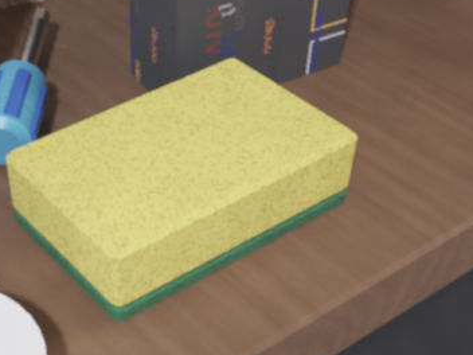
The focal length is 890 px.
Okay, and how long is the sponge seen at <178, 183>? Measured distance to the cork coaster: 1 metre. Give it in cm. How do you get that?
Depth ~ 30.4 cm
Opposite edges: (43, 249), (309, 106)
Span in pixels = sqrt((309 - 43)**2 + (249 - 106)**2) = 302 px
Physical span = depth * span in pixels / focal length = 30.4 * 302 / 890 = 10.3 cm
